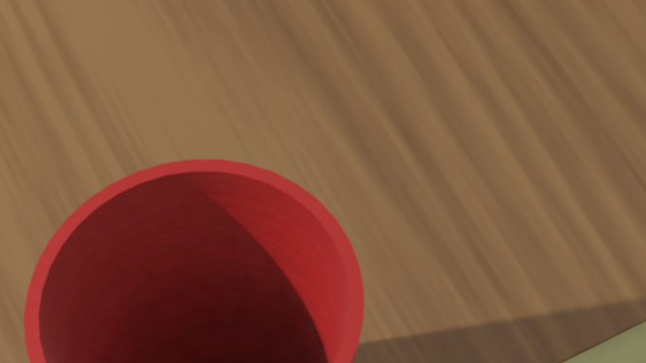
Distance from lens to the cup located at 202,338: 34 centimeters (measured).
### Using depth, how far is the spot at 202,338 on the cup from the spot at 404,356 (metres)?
About 0.044 m

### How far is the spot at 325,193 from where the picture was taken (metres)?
About 0.375 m

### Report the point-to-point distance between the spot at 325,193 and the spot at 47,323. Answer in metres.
About 0.101 m

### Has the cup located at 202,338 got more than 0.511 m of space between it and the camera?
No

